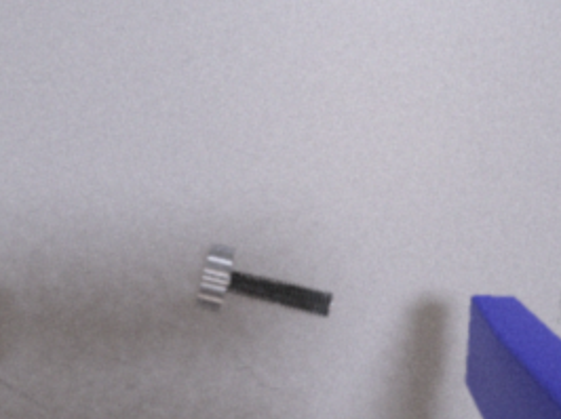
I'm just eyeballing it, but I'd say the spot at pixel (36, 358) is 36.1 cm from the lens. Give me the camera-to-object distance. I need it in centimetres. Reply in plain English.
The spot at pixel (36, 358) sits 19.3 cm from the camera.
